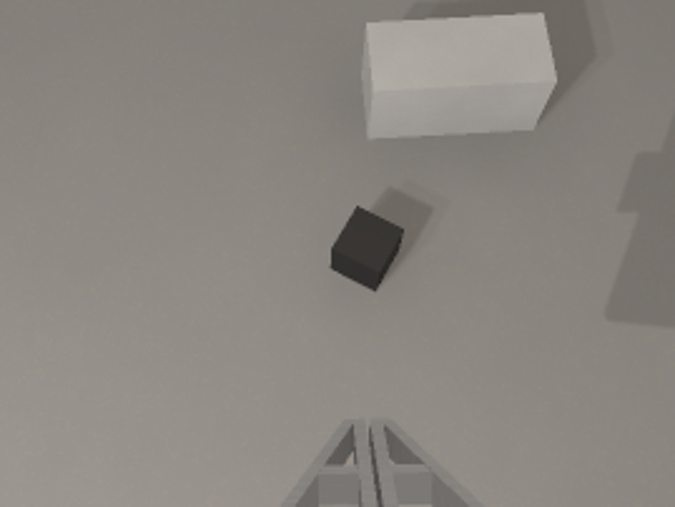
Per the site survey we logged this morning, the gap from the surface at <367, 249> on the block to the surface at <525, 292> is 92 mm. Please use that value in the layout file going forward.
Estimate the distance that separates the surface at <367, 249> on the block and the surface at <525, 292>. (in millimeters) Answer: 92 mm
